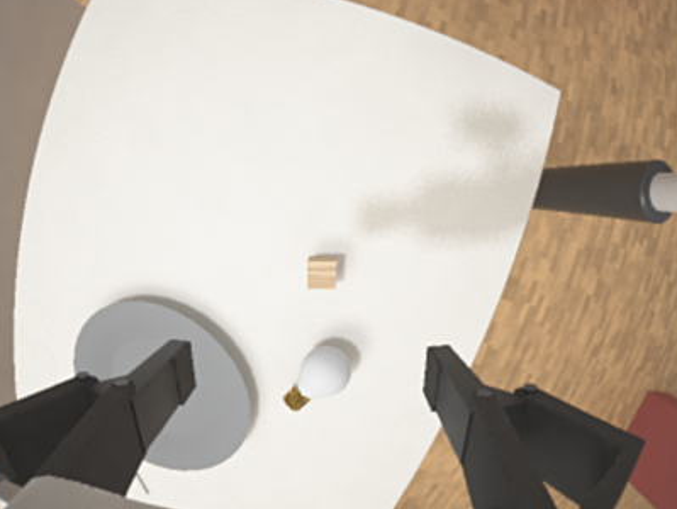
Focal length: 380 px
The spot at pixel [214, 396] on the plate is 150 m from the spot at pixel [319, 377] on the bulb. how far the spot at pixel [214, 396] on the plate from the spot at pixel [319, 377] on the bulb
About 150mm, going by the photo. Is 150 m a typo?
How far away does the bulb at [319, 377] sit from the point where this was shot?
Maybe 369mm.
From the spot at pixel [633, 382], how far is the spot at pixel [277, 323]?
That's roughly 1711mm.
